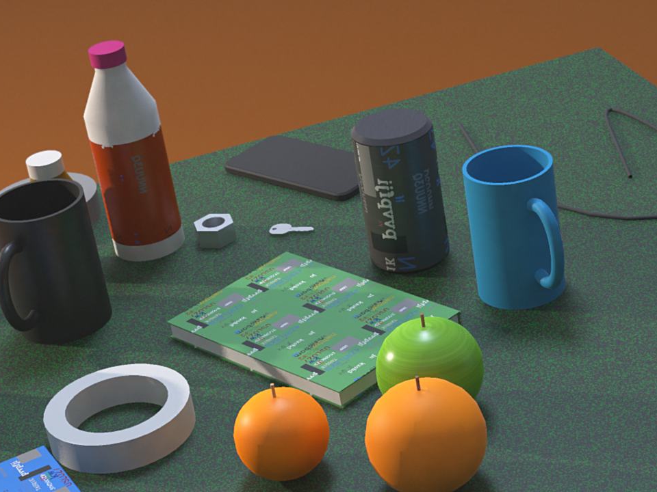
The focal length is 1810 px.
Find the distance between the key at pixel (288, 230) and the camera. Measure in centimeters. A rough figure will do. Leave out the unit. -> 157
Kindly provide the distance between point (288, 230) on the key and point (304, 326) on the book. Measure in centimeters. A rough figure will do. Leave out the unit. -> 19
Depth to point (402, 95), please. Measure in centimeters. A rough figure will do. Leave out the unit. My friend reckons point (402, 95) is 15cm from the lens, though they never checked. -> 383
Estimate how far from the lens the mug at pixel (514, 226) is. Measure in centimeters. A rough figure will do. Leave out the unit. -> 136
